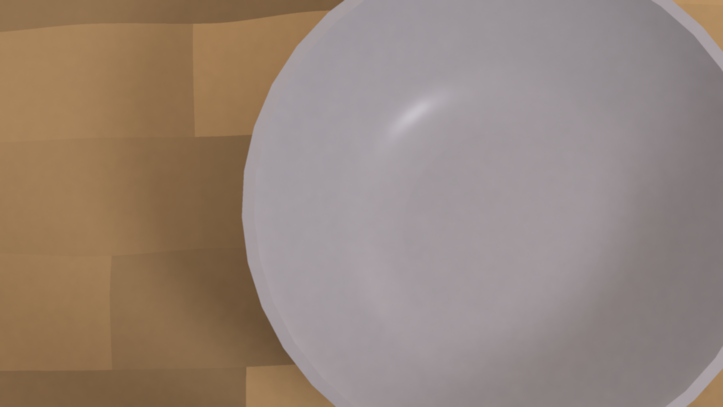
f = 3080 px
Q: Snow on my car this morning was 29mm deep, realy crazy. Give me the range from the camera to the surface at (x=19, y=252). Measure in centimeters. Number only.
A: 78.9
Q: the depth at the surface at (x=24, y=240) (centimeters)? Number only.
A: 79
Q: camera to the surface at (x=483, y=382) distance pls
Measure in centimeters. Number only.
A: 77.4
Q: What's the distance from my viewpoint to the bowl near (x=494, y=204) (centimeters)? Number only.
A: 78.7
